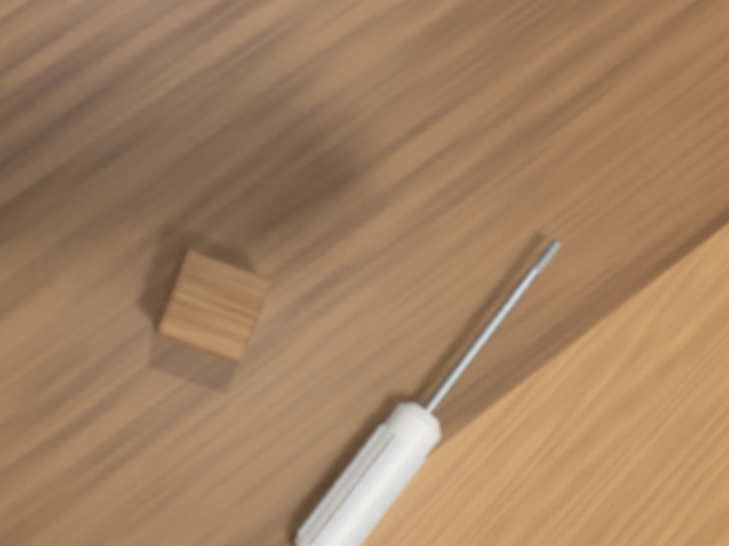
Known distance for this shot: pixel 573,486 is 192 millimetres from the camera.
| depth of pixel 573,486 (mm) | 192 |
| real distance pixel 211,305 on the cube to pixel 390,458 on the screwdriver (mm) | 48 |
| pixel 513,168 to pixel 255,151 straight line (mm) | 55 |
